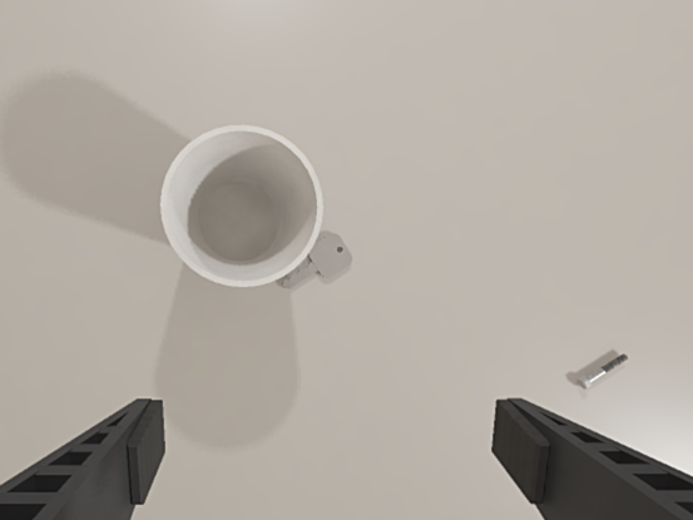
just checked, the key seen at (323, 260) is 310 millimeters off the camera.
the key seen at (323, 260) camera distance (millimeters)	310
